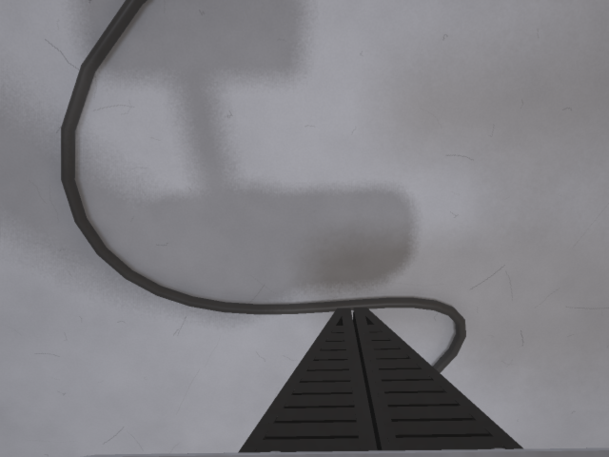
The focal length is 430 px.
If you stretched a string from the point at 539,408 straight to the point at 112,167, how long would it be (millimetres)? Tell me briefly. That's roughly 267 mm.
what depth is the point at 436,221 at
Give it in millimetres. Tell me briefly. 202 mm, roughly.
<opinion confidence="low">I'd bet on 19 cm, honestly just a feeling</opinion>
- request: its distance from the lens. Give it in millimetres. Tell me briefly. It's roughly 202 mm from the lens.
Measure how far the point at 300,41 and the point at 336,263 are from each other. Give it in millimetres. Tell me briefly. Close to 100 mm.
